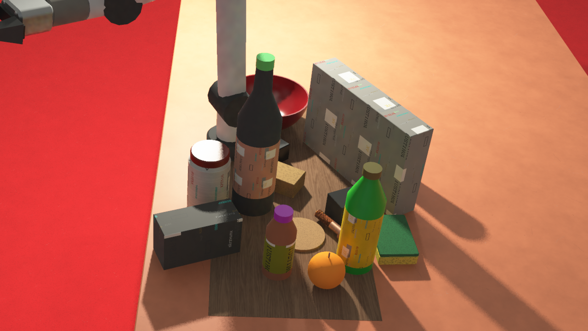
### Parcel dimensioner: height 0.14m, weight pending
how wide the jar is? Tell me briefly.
Approximately 0.07m.

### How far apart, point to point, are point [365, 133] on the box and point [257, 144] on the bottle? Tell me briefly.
About 0.23m, straight-line.

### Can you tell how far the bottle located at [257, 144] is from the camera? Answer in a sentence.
I'd say 1.34m.

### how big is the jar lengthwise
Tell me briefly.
close to 0.11m

